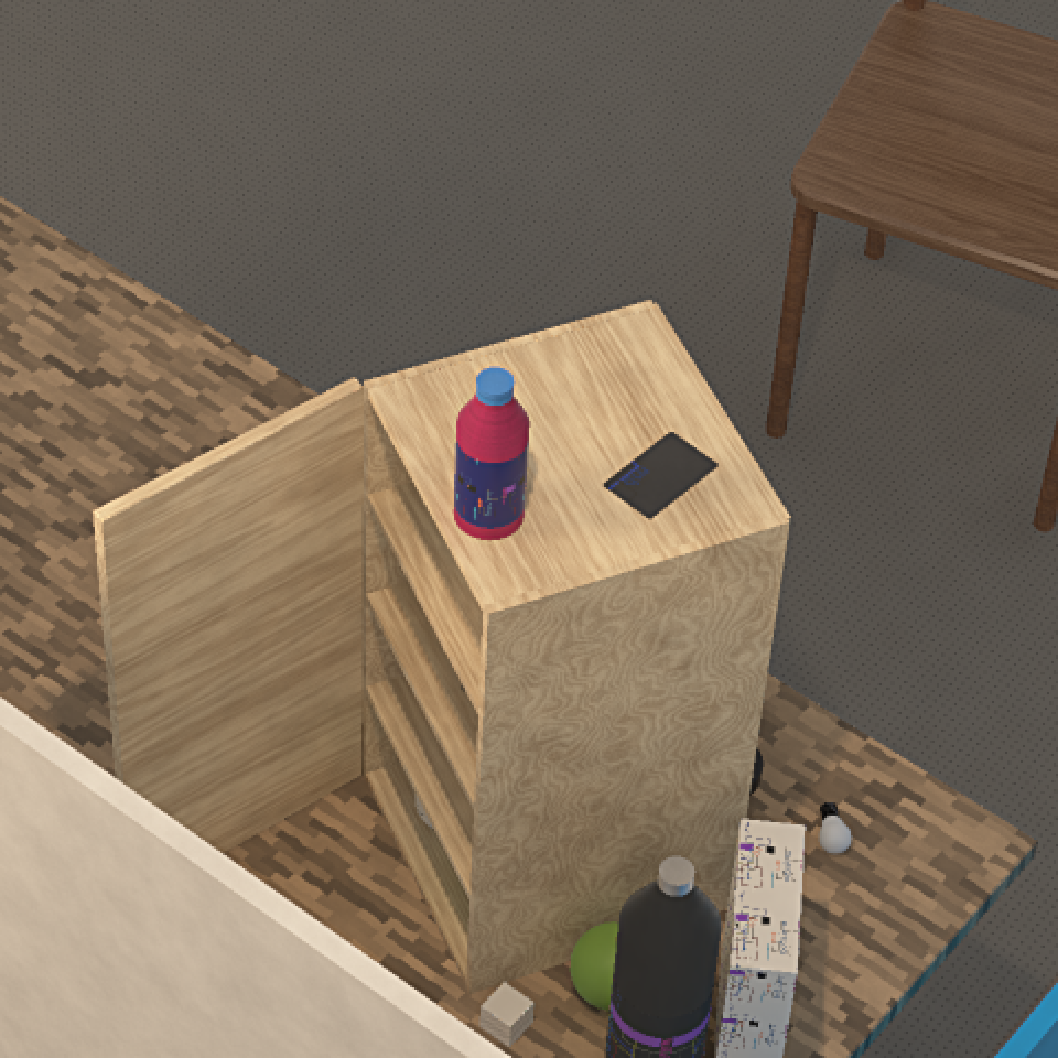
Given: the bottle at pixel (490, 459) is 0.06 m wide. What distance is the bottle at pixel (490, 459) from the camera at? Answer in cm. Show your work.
Physical size = 6.0 cm (from the question)
Opposite edges: (457, 452), (527, 452)
Size in the image = 527 − 457 = 70 px
Focal length ≈ 3450 px
Distance from the camera = focal length × physical size / size in the image = 3450 × 6.0 / 70 = 295.7 cm
